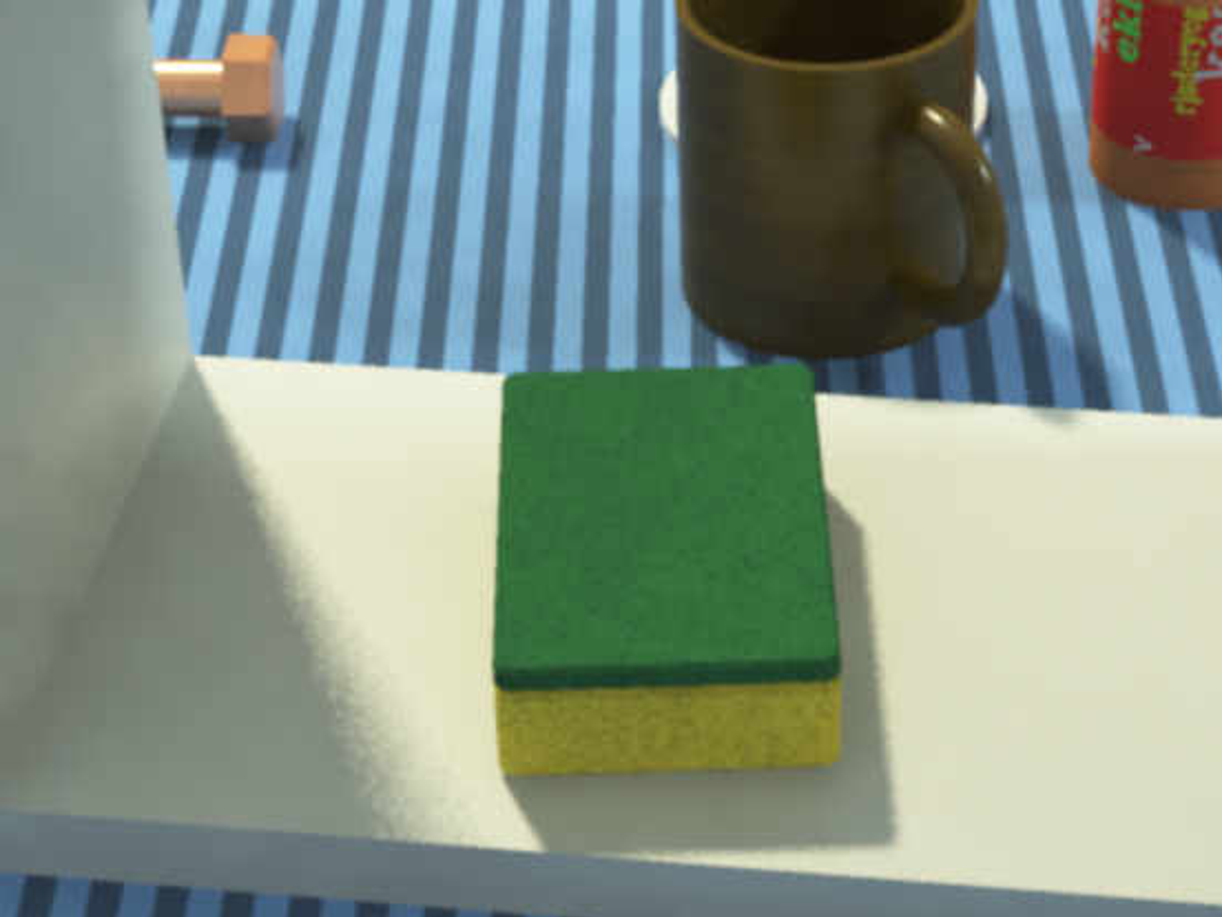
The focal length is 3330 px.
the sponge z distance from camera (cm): 67
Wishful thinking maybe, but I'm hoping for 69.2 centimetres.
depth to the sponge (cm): 67
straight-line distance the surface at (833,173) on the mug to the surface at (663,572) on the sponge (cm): 15
